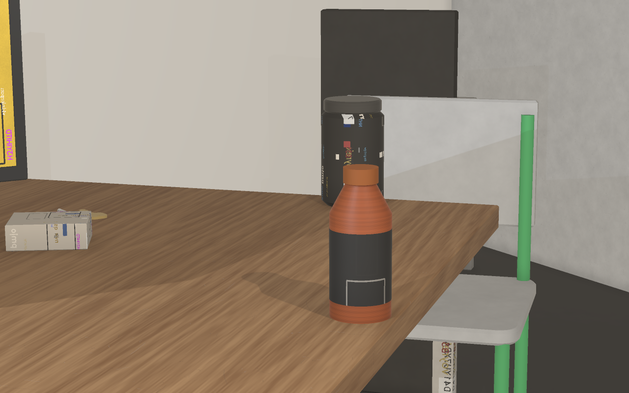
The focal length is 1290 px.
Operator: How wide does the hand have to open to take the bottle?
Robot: approximately 5 centimetres
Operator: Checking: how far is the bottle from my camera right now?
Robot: approximately 107 centimetres
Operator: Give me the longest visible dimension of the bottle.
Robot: approximately 13 centimetres
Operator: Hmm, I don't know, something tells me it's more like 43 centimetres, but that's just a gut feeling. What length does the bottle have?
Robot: approximately 13 centimetres
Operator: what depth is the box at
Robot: approximately 134 centimetres
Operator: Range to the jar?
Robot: approximately 153 centimetres
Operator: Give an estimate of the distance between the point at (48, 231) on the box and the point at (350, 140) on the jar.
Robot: approximately 39 centimetres
